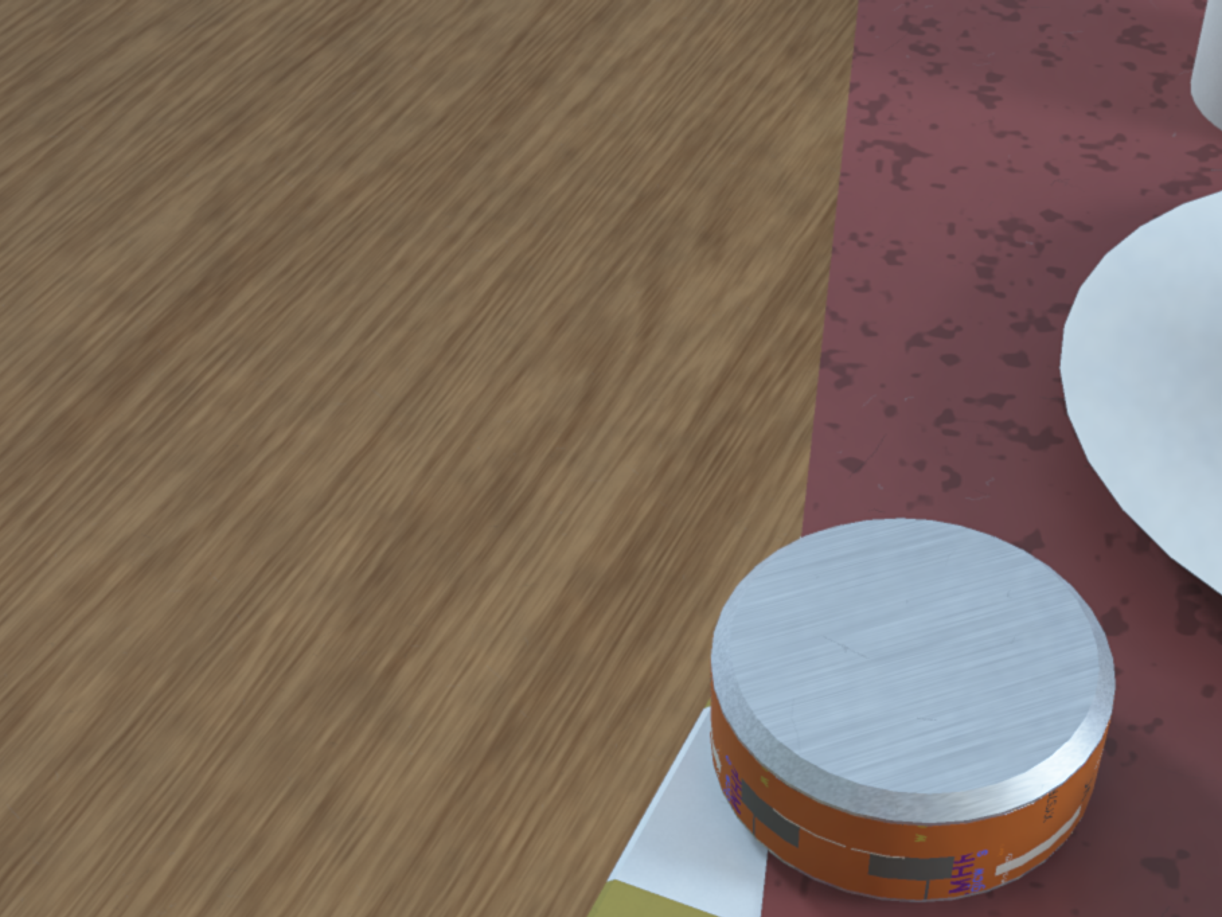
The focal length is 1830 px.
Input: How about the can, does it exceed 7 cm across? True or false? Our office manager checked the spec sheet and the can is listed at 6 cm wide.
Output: False.
